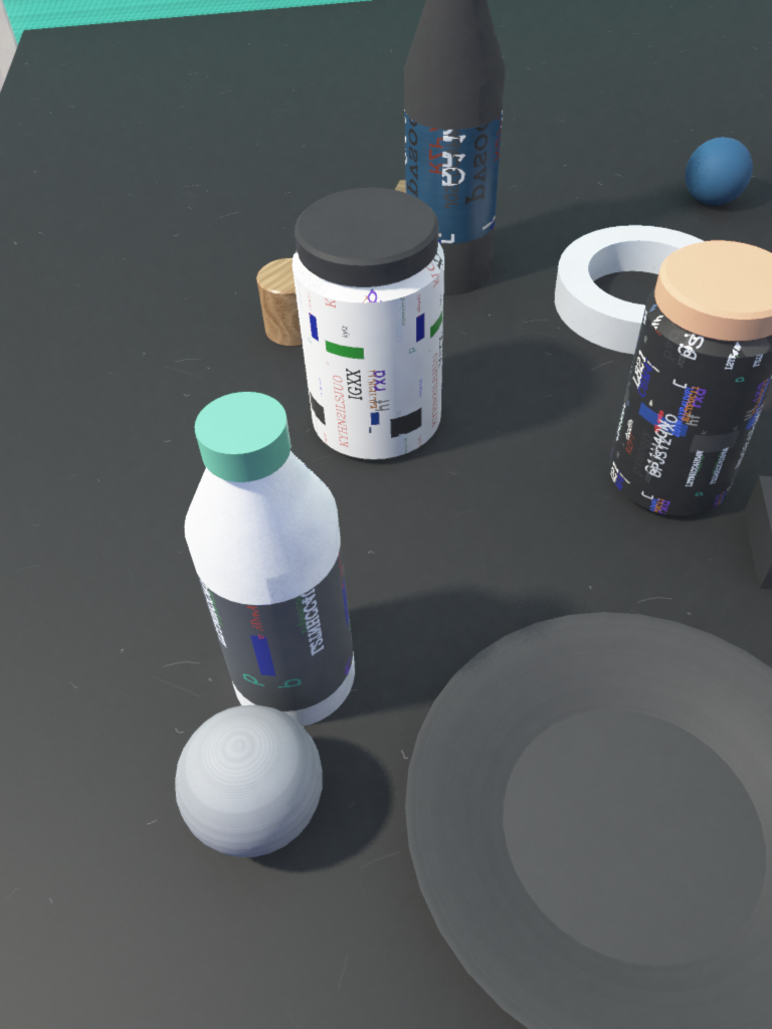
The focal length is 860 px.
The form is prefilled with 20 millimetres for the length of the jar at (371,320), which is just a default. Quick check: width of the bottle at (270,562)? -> about 53 millimetres
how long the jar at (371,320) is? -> about 141 millimetres
